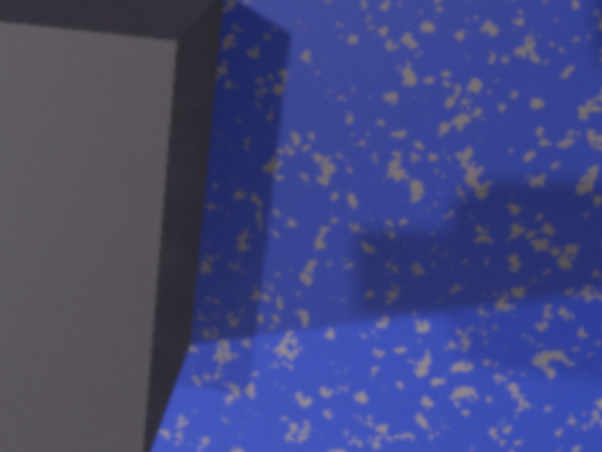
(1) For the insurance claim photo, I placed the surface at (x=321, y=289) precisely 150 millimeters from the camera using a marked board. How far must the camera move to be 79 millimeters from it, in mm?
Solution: 71
